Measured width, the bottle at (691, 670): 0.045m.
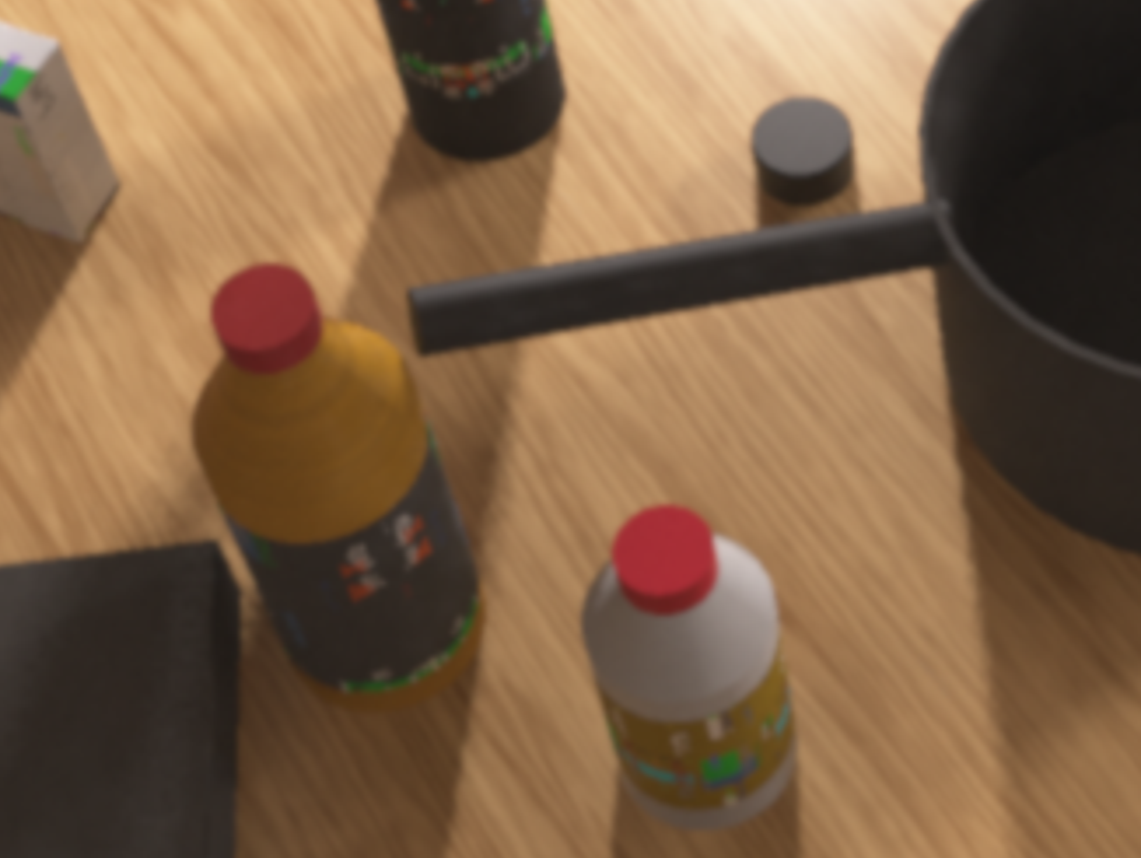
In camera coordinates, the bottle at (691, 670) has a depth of 0.707m.
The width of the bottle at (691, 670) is 0.045m.
